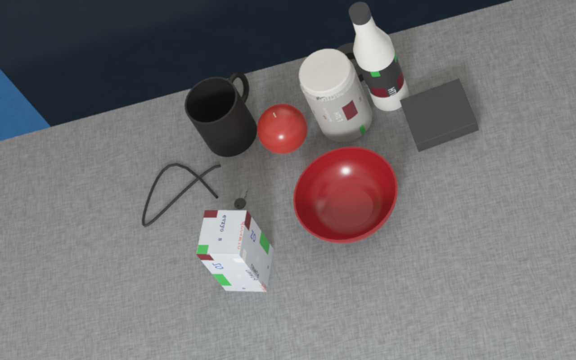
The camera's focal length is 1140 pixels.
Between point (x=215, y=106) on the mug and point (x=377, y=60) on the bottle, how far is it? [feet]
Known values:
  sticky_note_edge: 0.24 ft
1 ft
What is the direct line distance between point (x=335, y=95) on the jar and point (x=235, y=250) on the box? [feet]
0.9 ft
